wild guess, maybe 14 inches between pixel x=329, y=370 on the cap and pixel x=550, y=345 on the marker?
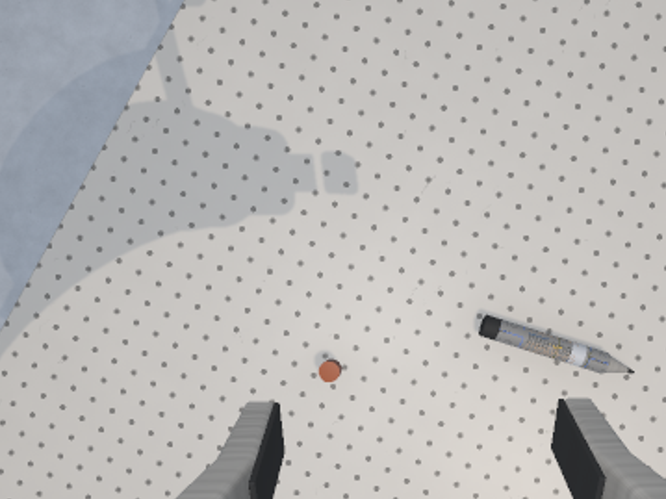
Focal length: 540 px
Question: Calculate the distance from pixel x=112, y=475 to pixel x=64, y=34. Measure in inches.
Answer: 48.9 inches.

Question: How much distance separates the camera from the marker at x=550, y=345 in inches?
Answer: 16.6 inches.

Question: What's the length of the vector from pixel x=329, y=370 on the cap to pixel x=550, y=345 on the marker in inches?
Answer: 7.2 inches.

